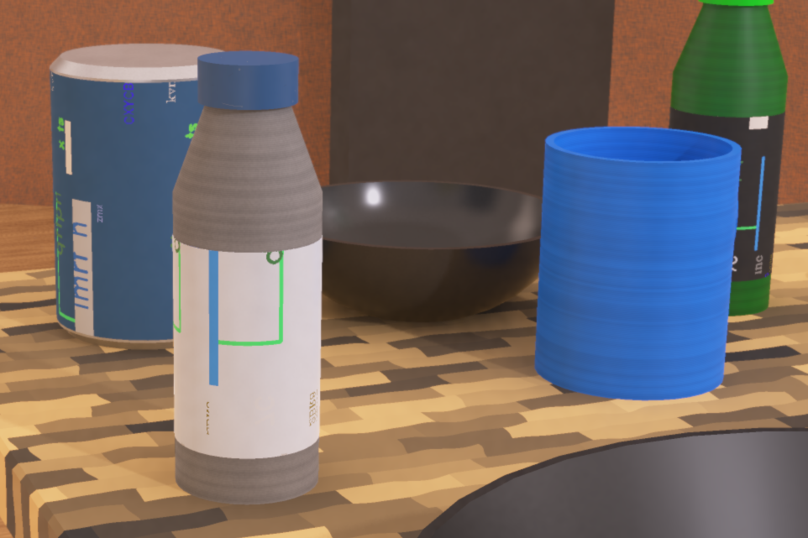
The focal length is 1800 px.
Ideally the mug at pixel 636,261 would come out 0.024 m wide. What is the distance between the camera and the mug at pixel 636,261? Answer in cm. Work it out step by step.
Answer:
Physical size: about 6.8 cm
Edge pixels: (540, 258), (731, 268)
Size in the image = sqrt((731 - 540)^2 + (268 - 258)^2) = 191 px
Depth = focal length * physical size / size in the image = 1800 * 6.8 / 191 = 64.1 cm
